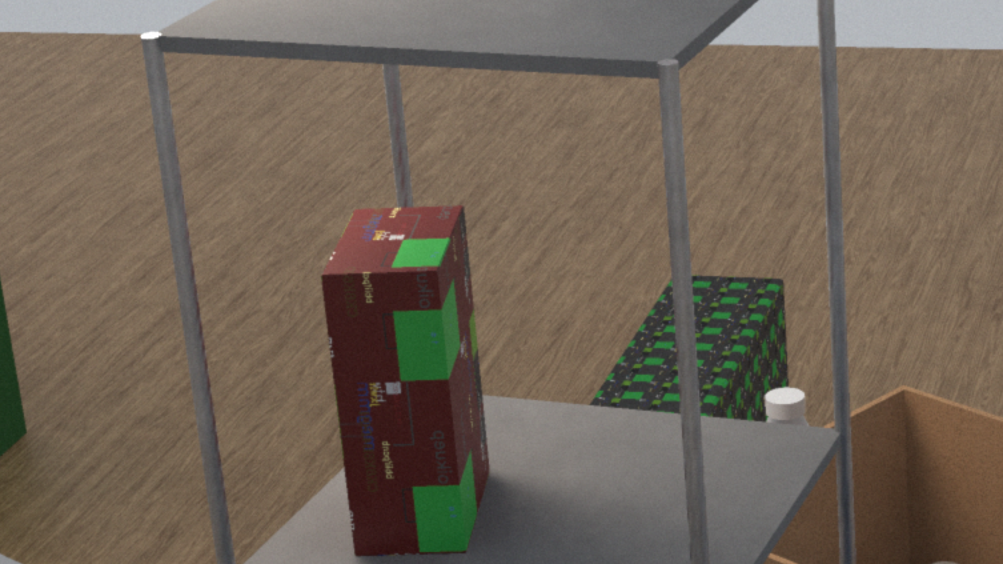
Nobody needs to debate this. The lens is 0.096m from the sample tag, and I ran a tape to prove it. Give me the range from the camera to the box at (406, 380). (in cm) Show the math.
Actual size ≈ 18.9 cm
Edge pixels: (389, 209), (423, 554)
Size in pixels = √((423 - 389)² + (554 - 209)²) = 347 px
Focal length ≈ 2530 px
Distance = focal length × actual size / size in pixels = 2530 × 18.9 / 347 = 137.8 cm
